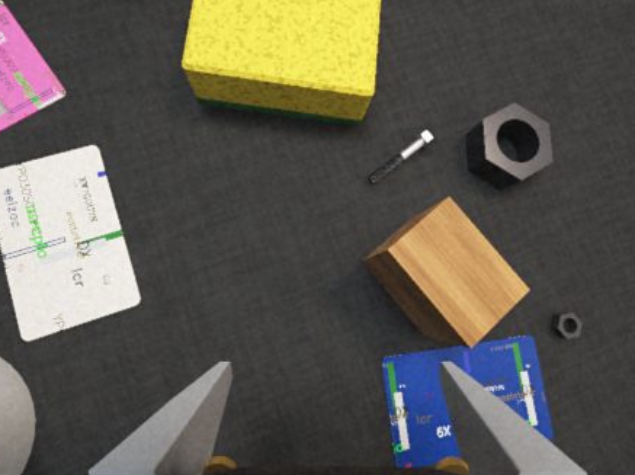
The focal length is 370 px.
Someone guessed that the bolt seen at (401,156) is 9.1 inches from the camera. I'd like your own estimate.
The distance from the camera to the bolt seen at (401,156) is 8 inches.
